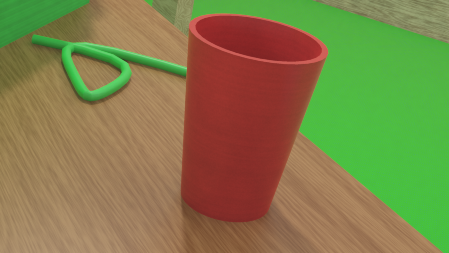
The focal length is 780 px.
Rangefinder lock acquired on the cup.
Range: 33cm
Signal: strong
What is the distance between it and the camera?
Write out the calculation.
Distance ≈ 33.0 cm (as stated)
No estimate is needed, so the answer is 33.0 cm.
